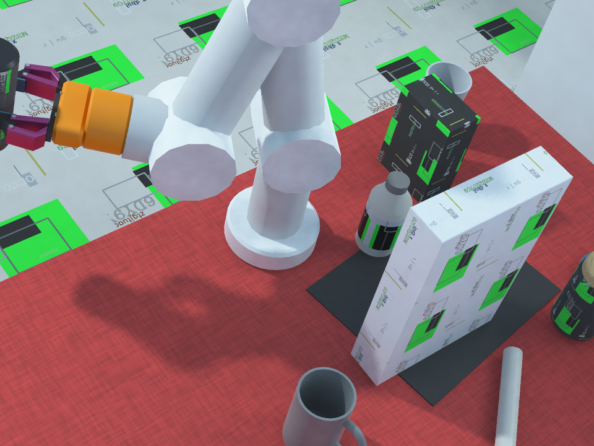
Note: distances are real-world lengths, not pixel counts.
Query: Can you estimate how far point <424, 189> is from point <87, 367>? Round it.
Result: 0.54m.
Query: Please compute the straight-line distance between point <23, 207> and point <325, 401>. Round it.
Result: 1.24m.
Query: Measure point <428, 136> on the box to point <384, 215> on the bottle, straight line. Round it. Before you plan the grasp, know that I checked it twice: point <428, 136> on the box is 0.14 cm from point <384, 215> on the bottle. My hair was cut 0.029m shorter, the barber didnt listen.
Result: Roughly 0.14m. The 0.14 cm figure must have the wrong number or unit.
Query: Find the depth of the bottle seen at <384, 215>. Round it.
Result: 1.32m.
